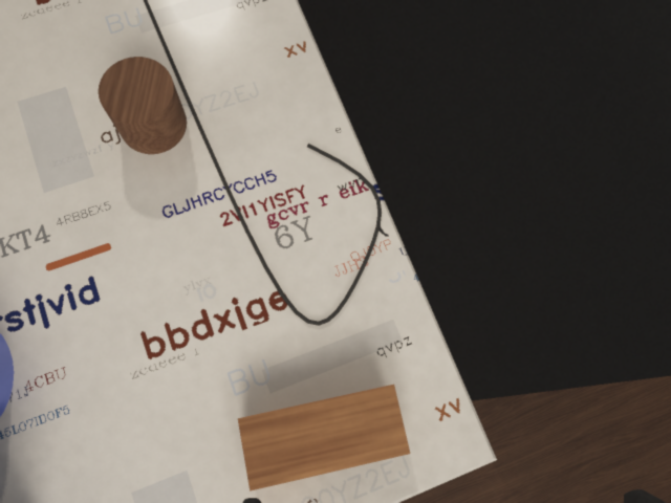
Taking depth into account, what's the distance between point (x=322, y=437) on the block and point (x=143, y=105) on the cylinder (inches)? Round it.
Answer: 9 in
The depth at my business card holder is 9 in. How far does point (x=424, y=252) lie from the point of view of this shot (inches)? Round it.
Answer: 43 in
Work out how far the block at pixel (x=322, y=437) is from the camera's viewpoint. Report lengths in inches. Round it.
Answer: 14 in
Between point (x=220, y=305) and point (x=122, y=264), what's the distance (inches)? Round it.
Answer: 3 in
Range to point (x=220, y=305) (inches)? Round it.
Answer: 16 in
